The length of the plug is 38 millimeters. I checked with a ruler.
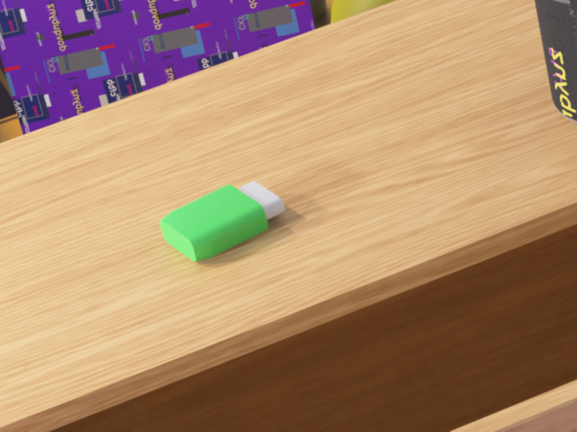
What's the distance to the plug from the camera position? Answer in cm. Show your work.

Real size ~ 3.8 cm, as given
Endpoints: (170, 244), (273, 193)
Size in pixels = sqrt((273 - 170)**2 + (244 - 193)**2) = 115 px
Focal length ~ 2640 px
Depth = focal length * real size / size in pixels = 2640 * 3.8 / 115 = 87.2 cm
